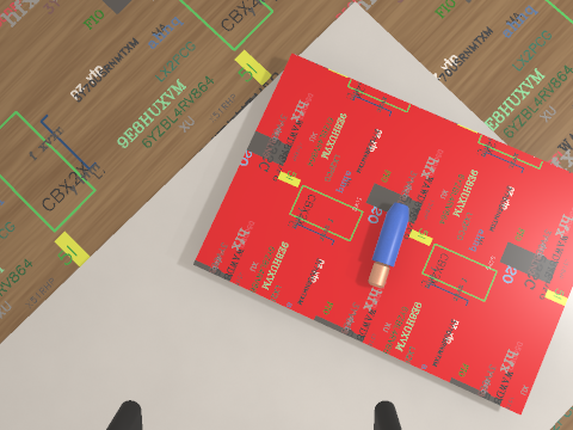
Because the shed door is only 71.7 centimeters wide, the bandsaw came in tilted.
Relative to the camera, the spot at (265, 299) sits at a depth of 30.9 centimeters.
